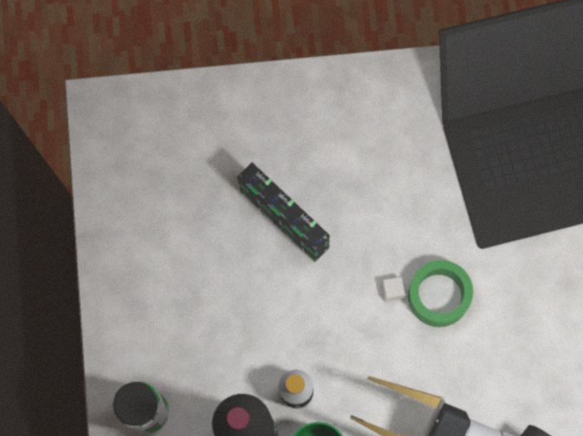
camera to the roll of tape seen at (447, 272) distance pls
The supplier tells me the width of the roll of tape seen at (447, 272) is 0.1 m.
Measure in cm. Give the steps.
Physical size ≈ 10.0 cm, as given
Endpoints: (412, 279), (468, 307)
Size in pixels = sqrt((468 - 412)^2 + (307 - 279)^2) = 63 px
Focal length ≈ 1180 px
Distance from the camera = focal length * physical size / size in pixels = 1180 * 10.0 / 63 = 187.3 cm
